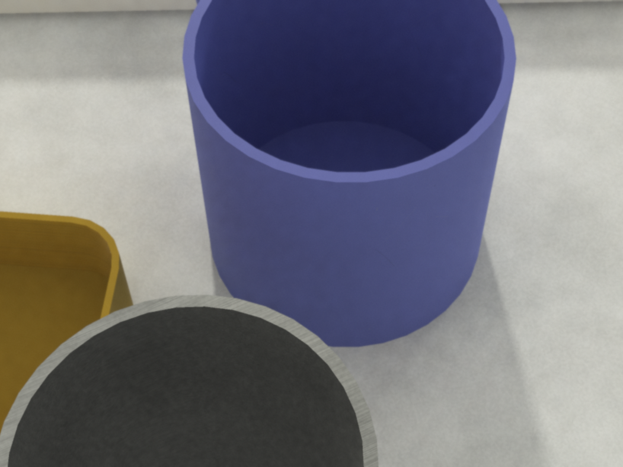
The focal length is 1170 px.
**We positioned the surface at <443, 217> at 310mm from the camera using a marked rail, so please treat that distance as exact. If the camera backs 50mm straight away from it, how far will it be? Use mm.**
360mm

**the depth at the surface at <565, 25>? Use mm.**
426mm

